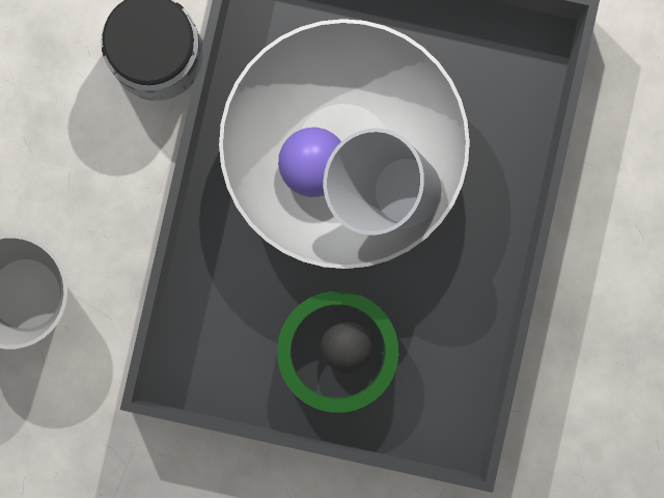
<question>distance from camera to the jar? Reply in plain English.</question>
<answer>The distance from the camera to the jar is 5.1 feet.</answer>
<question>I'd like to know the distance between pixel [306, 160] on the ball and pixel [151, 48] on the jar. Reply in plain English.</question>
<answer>Measured point to point, pixel [306, 160] on the ball and pixel [151, 48] on the jar are 0.5 feet apart.</answer>
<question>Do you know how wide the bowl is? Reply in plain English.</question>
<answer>For the bowl, the width is 0.6 feet.</answer>
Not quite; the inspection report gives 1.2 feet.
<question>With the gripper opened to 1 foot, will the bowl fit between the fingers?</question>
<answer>No.</answer>
